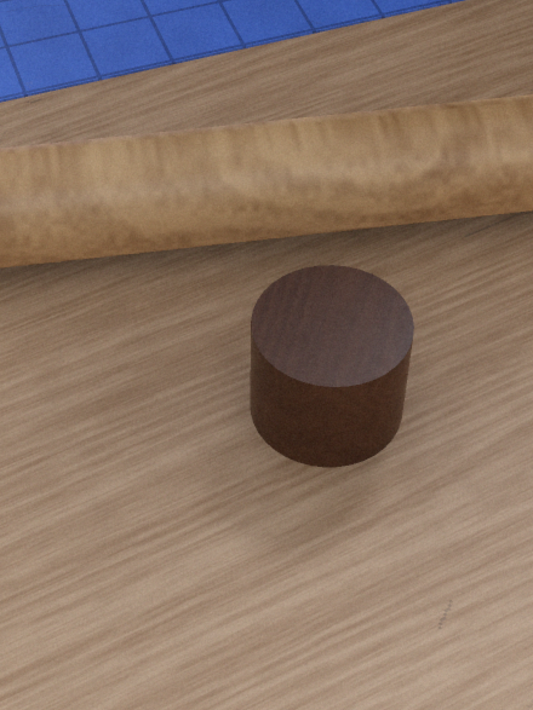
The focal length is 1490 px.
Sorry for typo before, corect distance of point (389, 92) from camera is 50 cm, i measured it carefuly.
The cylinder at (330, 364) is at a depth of 37.8 cm.
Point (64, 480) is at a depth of 39.5 cm.
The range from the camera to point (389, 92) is 50 cm.
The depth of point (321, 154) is 43 cm.
